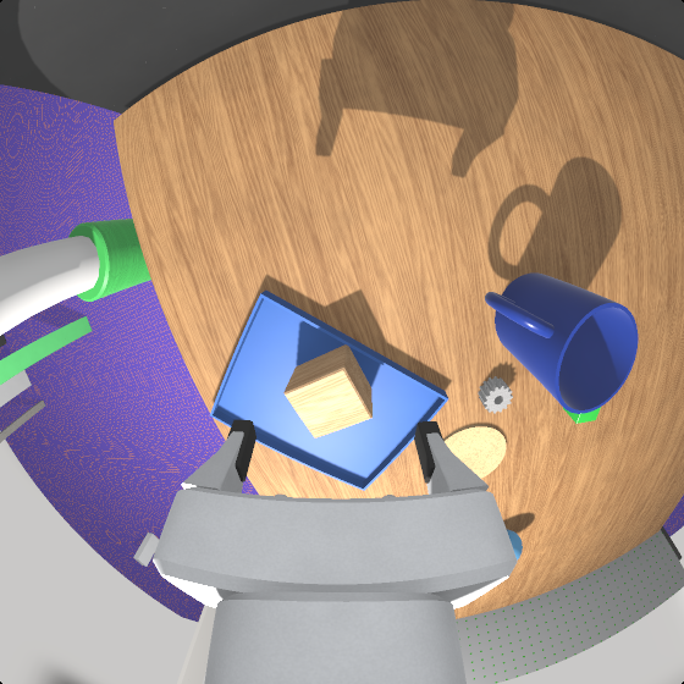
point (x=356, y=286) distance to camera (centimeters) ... 24.9
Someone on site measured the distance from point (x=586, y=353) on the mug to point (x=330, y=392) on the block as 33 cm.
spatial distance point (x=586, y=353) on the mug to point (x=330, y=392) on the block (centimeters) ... 33
